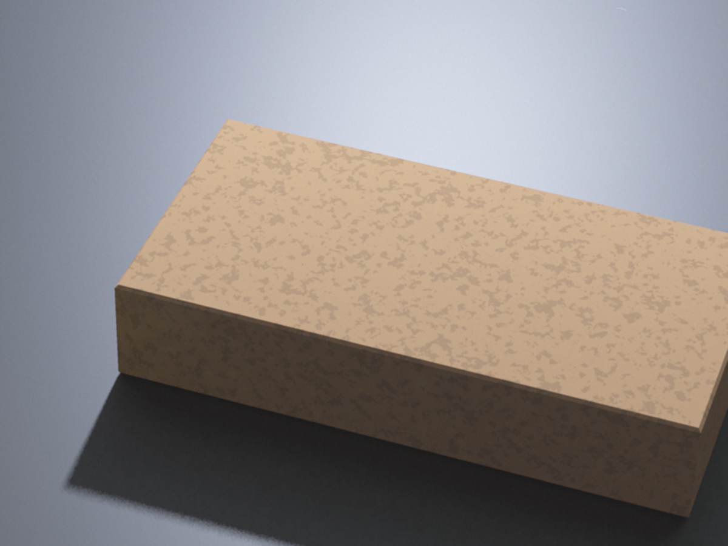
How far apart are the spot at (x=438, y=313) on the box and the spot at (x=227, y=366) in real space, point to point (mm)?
I'd say 54 mm.
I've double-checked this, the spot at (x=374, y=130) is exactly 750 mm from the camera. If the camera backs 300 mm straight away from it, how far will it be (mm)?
That comes to 1050 mm.
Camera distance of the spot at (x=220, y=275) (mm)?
The camera is 651 mm from the spot at (x=220, y=275).
